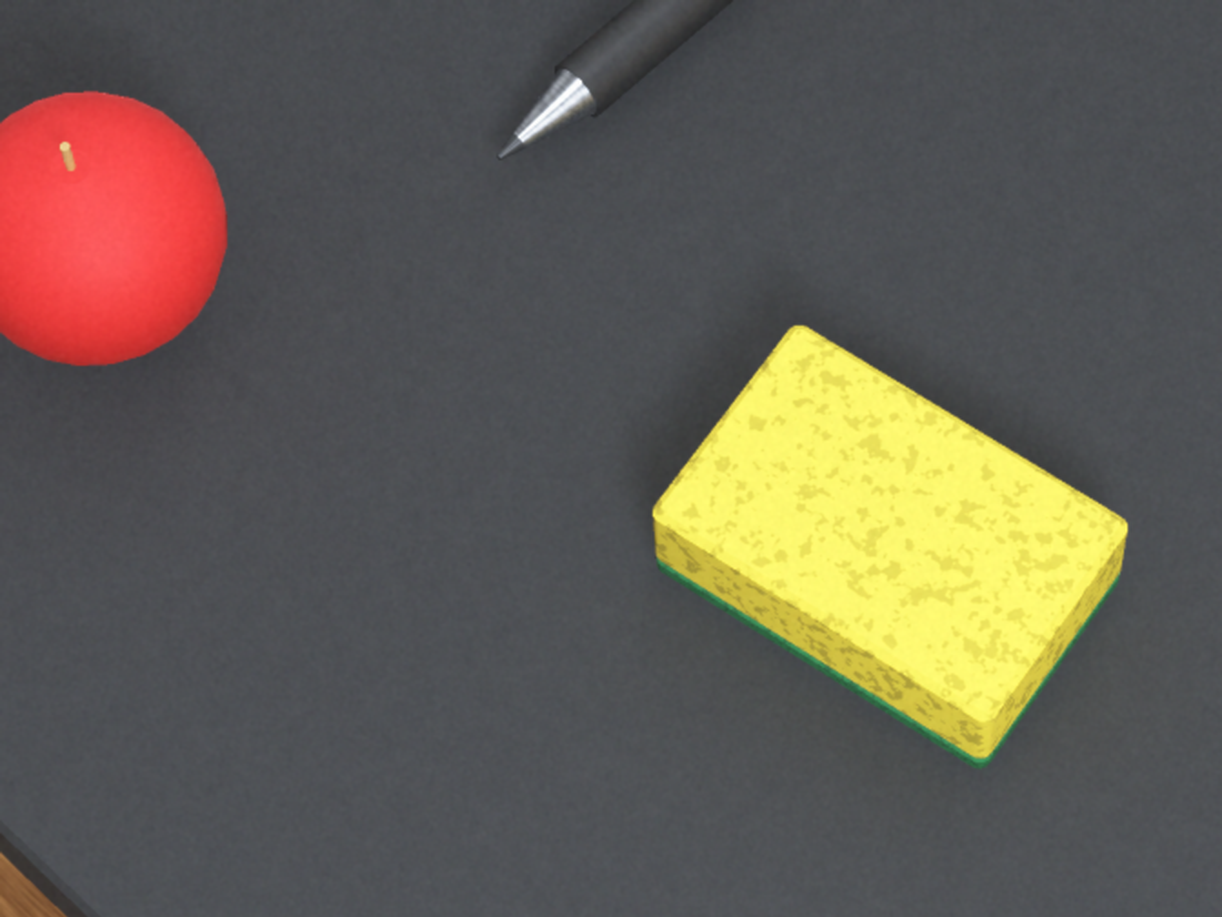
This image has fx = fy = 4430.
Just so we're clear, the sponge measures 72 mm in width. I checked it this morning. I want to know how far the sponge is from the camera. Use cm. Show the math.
Actual size = 7.2 cm (from the question)
Endpoints: (810, 665), (962, 423)
Apparent size = √((962 − 810)² + (665 − 423)²) = 286 px
Distance from the camera = focal length × actual size ÷ apparent size = 4430 × 7.2 ÷ 286 = 111.5 cm
